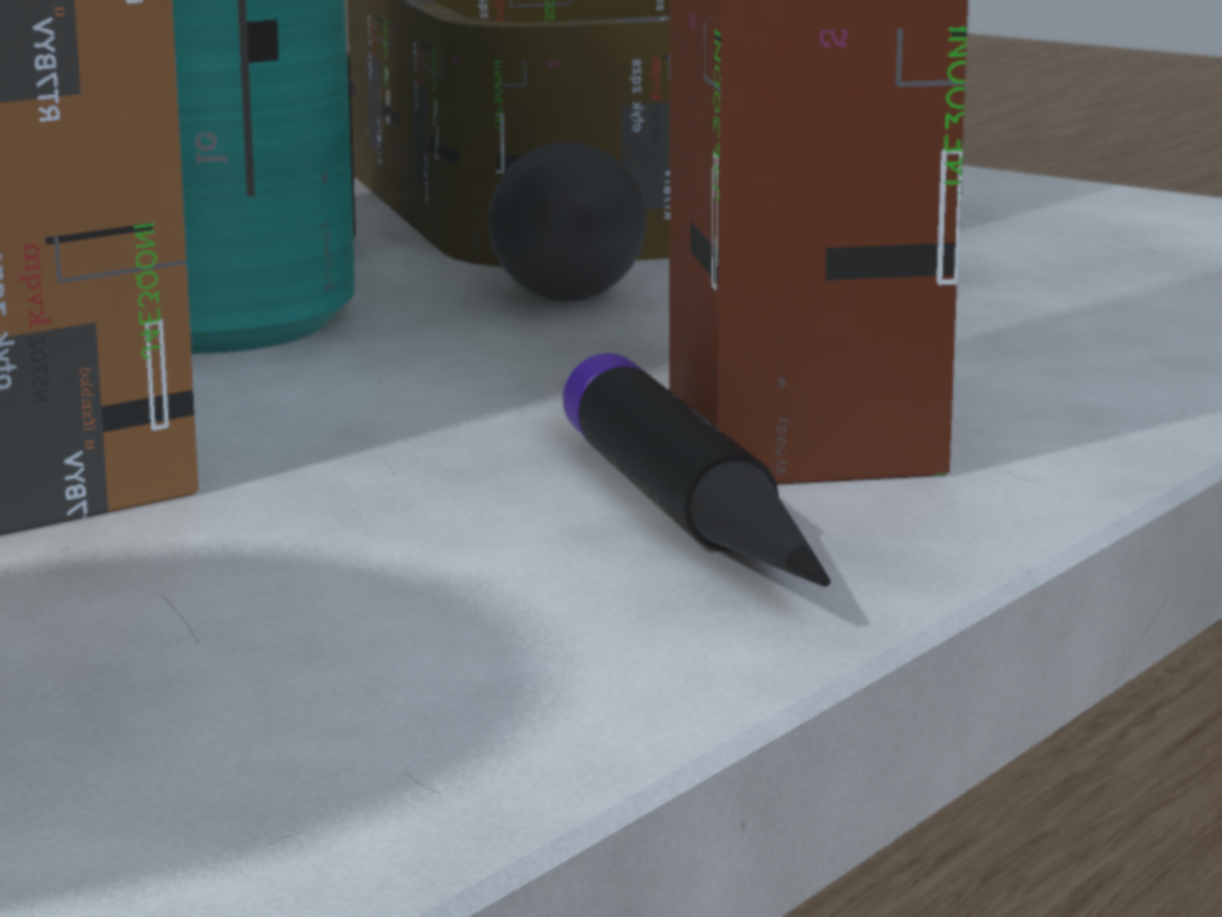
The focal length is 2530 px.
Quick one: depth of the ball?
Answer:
Seen from the camera, the ball lies at a depth of 51.8 cm.
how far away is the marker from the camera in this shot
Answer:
The camera is separated from the marker by 38.4 cm.
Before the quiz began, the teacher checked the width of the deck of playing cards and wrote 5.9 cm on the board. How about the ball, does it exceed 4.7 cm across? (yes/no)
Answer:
No.
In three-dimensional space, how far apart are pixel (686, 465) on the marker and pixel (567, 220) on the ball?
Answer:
The 3D distance between pixel (686, 465) on the marker and pixel (567, 220) on the ball comes to 14.4 cm.
